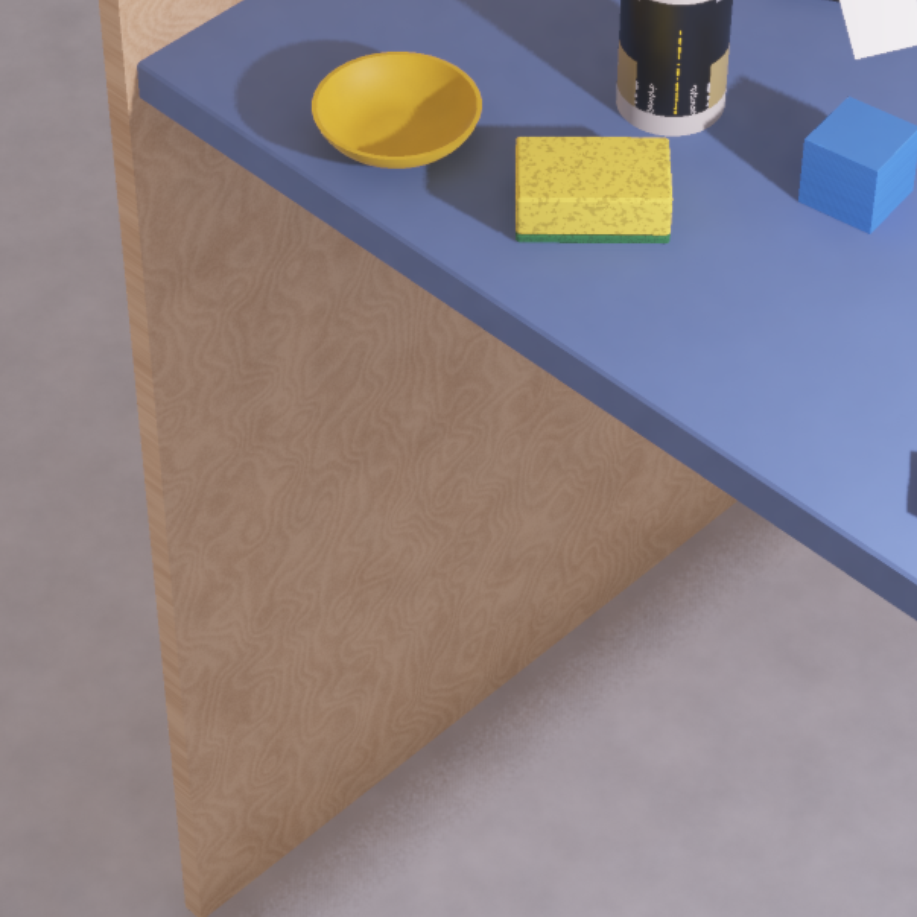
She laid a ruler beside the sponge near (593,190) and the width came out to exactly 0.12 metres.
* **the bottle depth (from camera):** 2.46 metres
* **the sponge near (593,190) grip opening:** 0.12 metres
